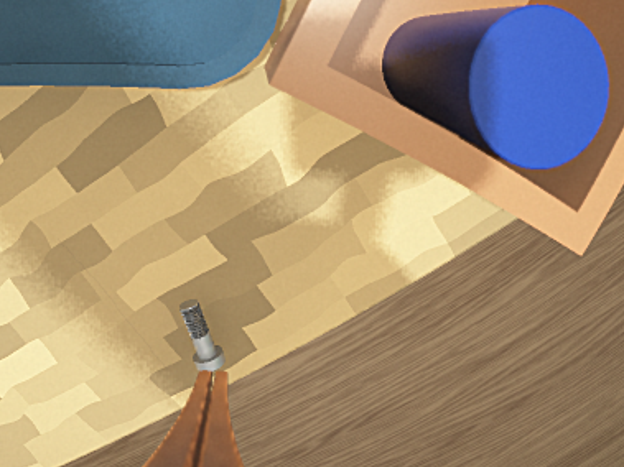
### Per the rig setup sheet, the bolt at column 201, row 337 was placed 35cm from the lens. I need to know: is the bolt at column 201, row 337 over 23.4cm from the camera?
Yes.

